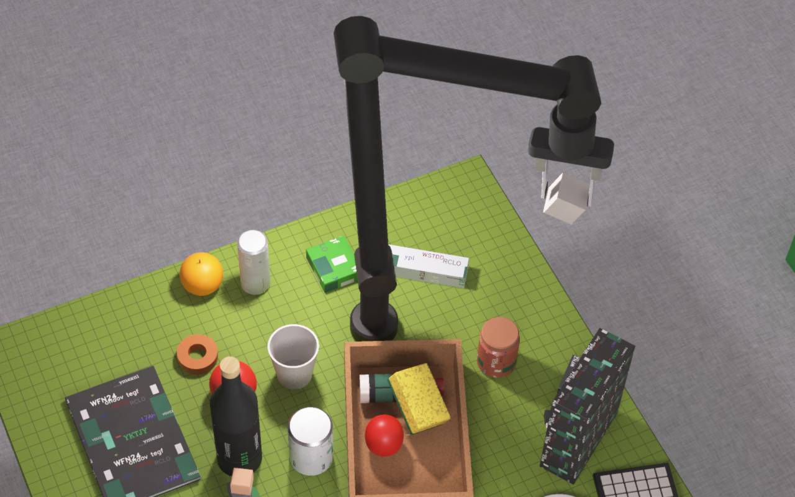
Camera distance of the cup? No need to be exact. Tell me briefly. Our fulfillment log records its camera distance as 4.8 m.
You said it's 4.8 m.
